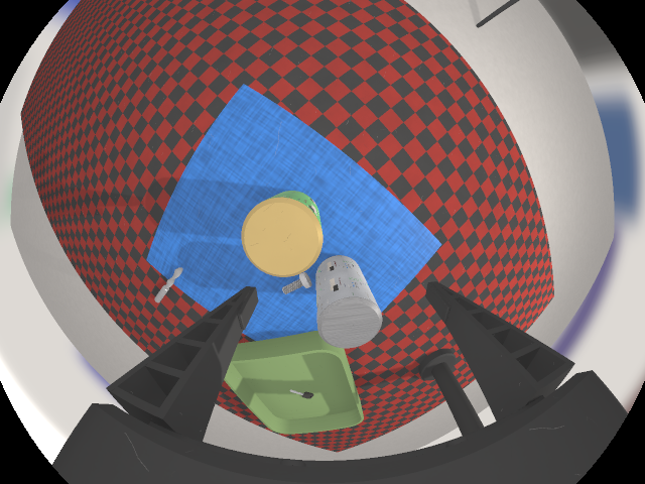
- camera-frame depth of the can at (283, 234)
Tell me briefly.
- About 18.5 centimetres.
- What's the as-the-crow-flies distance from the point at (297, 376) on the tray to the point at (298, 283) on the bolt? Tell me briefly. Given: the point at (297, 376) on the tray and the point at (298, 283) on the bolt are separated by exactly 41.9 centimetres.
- It's 41.9 centimetres, as stated.
